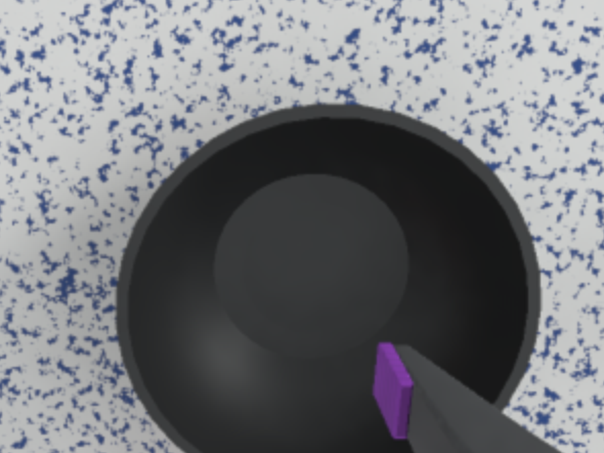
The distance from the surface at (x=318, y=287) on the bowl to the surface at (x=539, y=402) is 3 inches.
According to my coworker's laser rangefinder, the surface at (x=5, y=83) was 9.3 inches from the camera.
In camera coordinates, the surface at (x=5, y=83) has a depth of 9.3 inches.
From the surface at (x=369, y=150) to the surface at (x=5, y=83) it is 3.8 inches.
